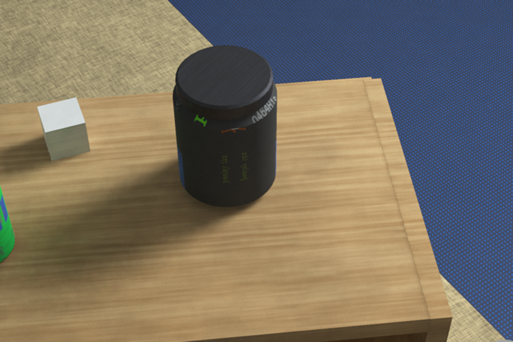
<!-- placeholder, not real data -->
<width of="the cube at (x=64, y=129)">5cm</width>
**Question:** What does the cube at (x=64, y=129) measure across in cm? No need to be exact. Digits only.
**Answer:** 4

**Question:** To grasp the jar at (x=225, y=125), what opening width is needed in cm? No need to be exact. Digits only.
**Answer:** 8

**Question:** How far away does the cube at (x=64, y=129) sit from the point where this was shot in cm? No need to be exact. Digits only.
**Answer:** 83

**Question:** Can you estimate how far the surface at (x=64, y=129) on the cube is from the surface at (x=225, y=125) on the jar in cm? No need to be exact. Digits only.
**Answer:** 17

